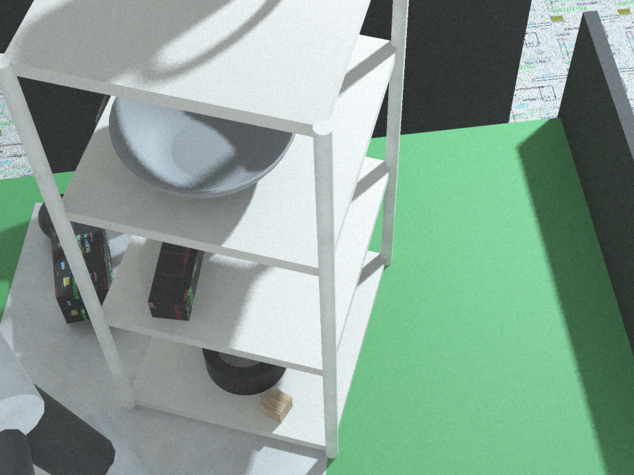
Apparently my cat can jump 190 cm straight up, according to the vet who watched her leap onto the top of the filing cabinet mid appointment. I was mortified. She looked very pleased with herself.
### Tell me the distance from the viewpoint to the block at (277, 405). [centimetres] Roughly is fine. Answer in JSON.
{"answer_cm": 143}

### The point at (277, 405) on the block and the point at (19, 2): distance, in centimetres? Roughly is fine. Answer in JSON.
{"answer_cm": 77}

